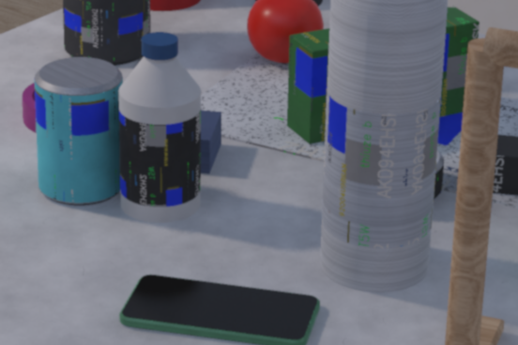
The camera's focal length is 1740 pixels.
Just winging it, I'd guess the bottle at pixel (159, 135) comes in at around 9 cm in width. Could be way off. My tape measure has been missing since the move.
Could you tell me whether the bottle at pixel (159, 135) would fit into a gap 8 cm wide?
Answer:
yes
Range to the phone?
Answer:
132 cm
